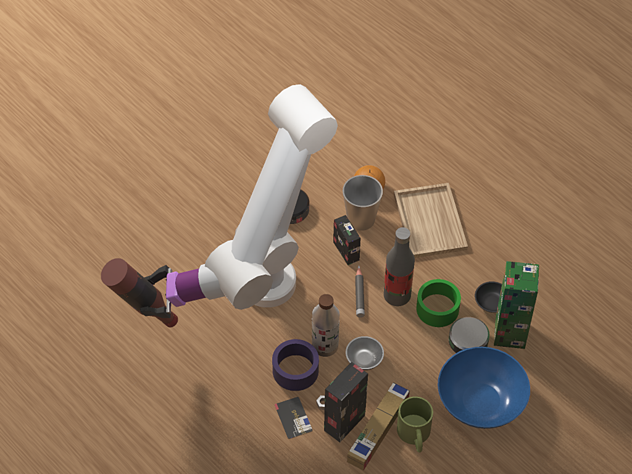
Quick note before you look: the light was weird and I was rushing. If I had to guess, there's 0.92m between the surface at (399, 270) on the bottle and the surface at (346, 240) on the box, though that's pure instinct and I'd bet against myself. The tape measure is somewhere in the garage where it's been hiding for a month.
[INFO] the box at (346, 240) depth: 3.33m
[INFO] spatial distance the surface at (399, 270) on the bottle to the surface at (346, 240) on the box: 0.17m
